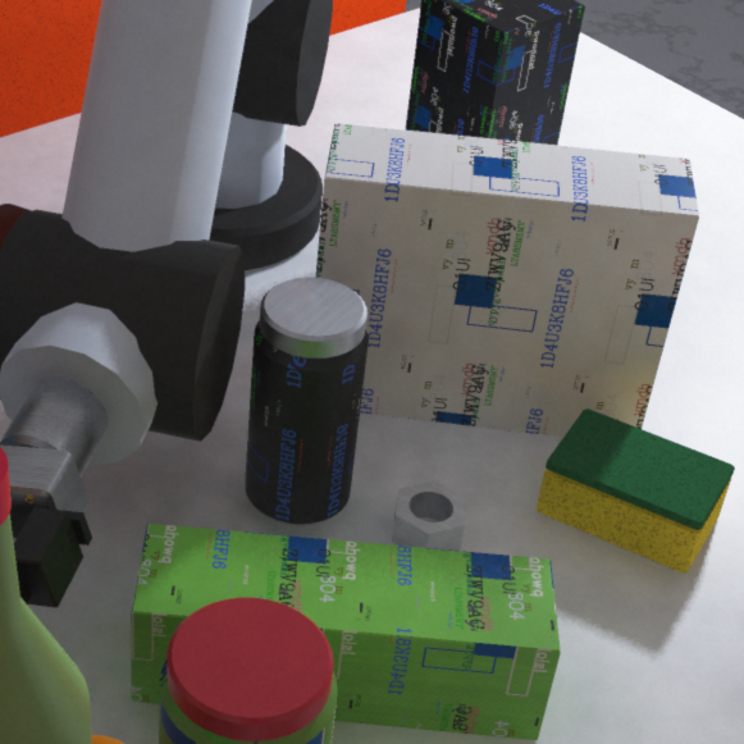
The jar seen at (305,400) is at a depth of 0.826 metres.
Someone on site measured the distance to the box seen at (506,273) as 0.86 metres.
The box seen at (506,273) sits 0.86 metres from the camera.
